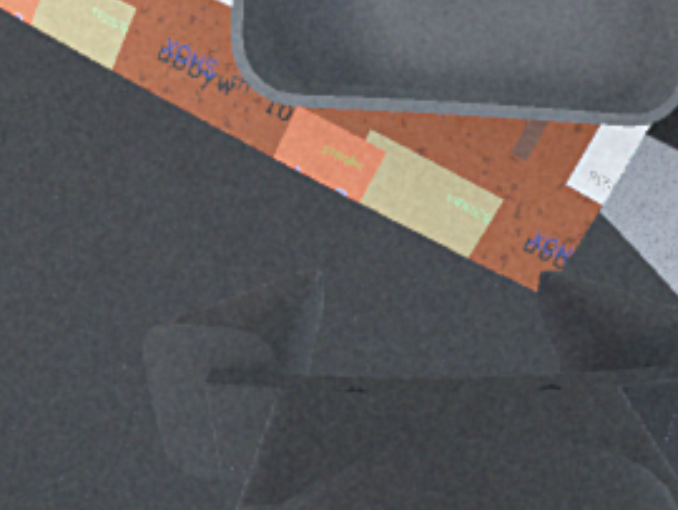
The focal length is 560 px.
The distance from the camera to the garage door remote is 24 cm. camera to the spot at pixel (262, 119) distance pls 38 cm.
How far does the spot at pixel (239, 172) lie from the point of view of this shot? 130 cm.
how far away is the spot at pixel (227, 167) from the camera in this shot 130 cm.
